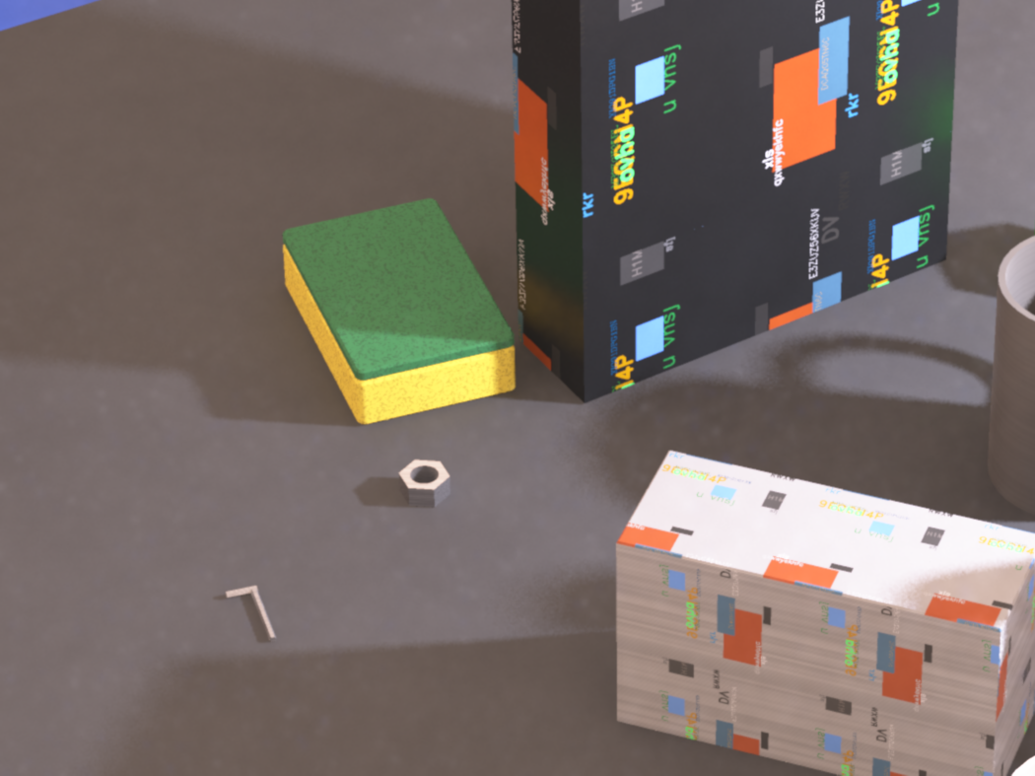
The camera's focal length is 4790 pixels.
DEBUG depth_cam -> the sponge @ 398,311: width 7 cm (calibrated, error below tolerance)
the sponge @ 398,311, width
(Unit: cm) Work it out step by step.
Physical size = 7.0 cm, as given
There's nothing to calculate: the width is 7.0 cm.
